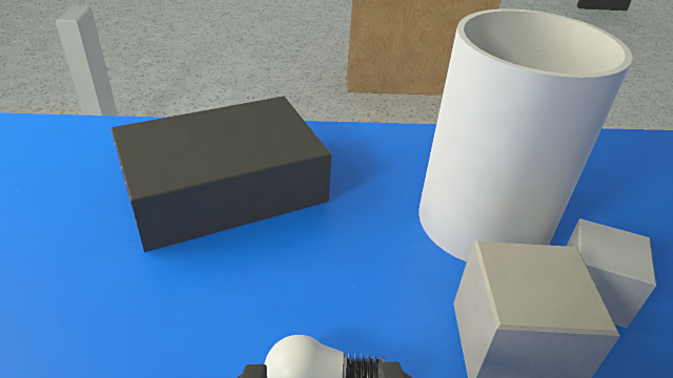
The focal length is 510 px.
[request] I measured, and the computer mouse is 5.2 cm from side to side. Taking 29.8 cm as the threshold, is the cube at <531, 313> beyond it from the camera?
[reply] Nope
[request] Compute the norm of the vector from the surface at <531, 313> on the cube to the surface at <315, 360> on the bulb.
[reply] Roughly 8.6 cm
